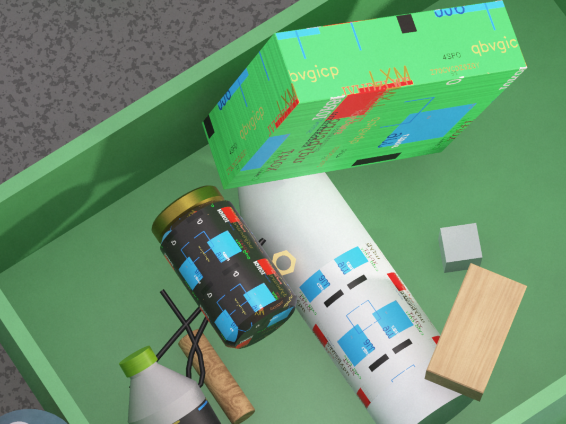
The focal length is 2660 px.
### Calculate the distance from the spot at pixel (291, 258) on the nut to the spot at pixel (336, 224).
About 5 cm, straight-line.

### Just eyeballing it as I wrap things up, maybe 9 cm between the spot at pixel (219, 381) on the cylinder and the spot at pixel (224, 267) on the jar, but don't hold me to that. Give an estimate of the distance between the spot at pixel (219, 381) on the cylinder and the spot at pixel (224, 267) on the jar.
Around 13 cm.

